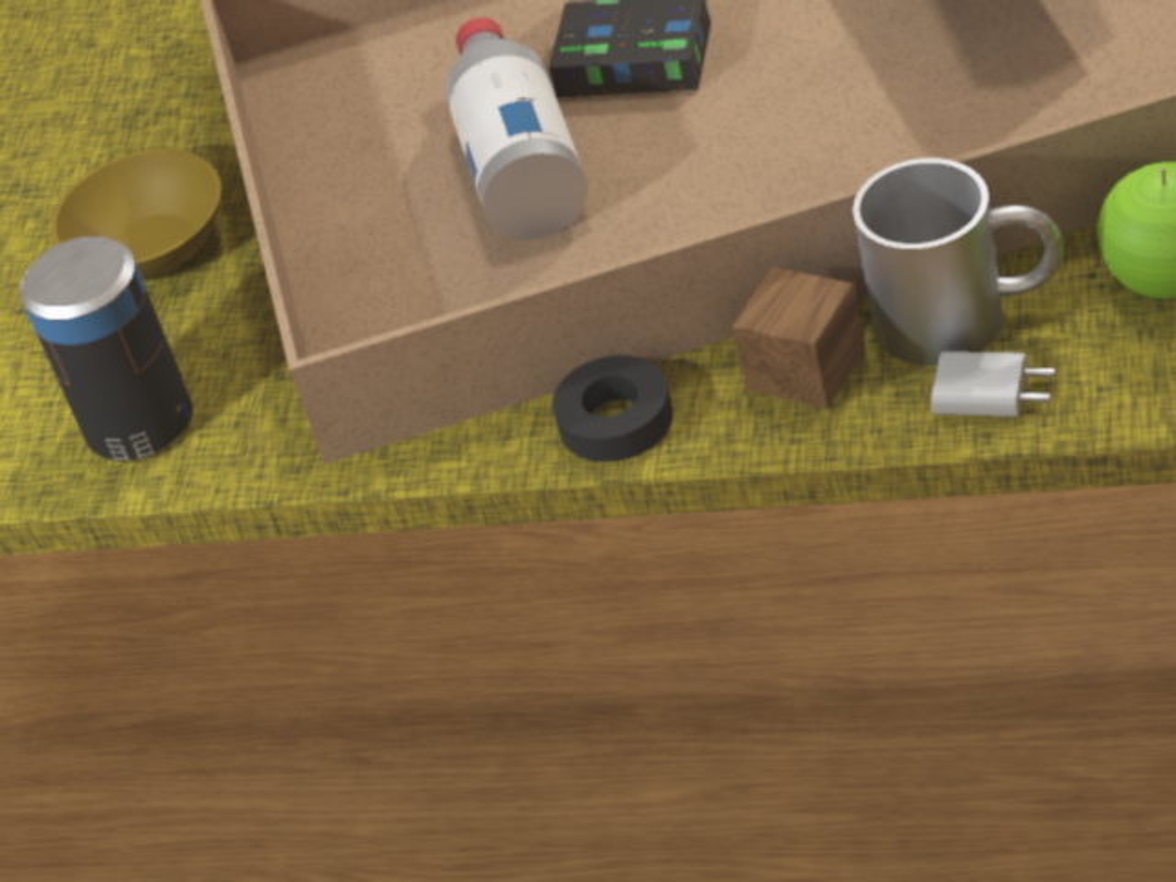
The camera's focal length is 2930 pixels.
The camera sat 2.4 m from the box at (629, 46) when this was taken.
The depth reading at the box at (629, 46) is 2.4 m.
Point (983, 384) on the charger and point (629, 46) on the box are 0.5 m apart.
